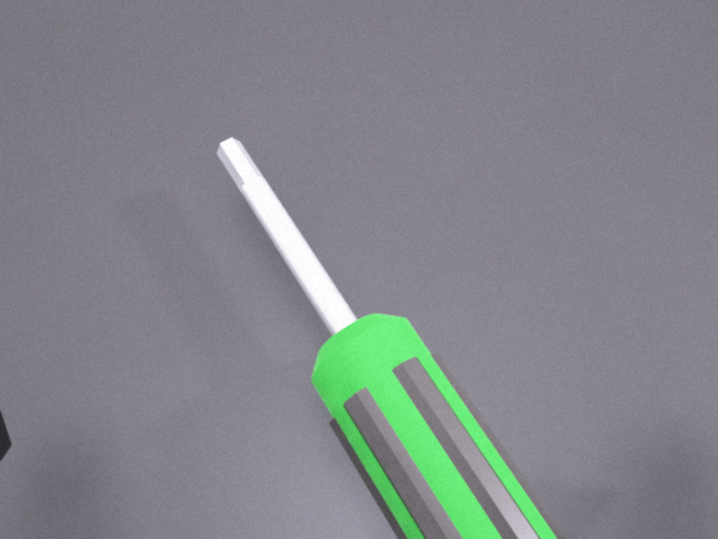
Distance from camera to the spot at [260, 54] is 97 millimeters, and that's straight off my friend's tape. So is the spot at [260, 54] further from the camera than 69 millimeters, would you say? yes
